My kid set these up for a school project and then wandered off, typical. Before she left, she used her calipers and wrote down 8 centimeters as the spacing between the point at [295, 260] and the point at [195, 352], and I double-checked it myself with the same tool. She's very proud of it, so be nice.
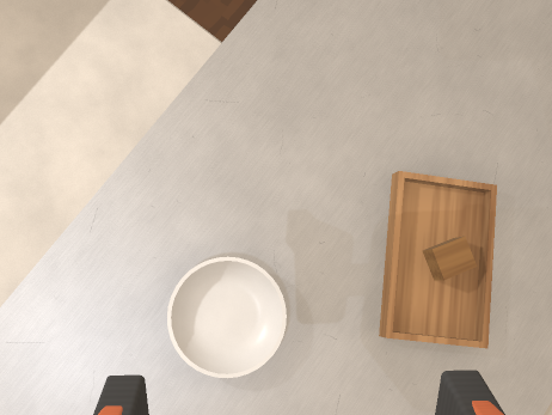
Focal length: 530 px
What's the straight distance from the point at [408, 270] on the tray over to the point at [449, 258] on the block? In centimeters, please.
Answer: It comes to 2.5 centimeters.
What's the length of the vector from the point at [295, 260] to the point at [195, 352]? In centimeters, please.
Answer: The answer is 8 centimeters.
